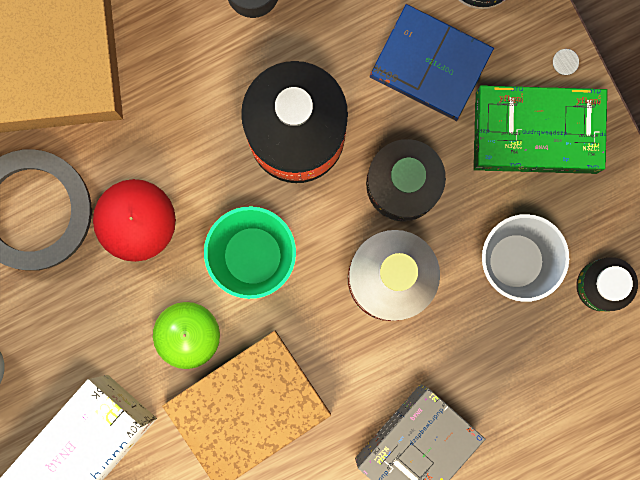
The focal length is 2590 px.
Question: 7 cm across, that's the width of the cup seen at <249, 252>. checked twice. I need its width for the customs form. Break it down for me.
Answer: Real size = 7.0 cm (your figure)
No estimate is needed, so the answer is 7.0 cm.
